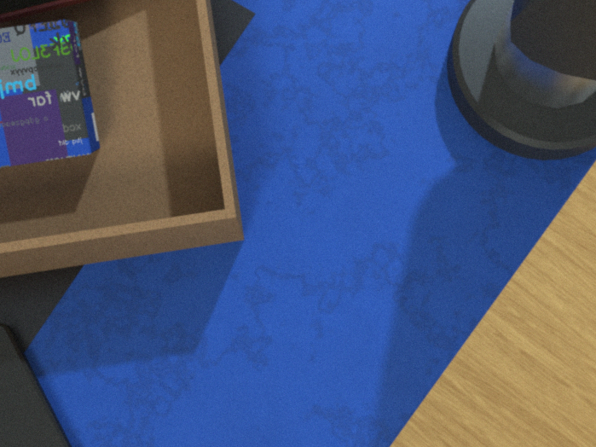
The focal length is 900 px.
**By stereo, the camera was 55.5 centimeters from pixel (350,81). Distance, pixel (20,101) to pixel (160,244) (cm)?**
11.2cm

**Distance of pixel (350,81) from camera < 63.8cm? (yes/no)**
yes

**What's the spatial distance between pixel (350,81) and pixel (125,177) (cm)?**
14.9cm

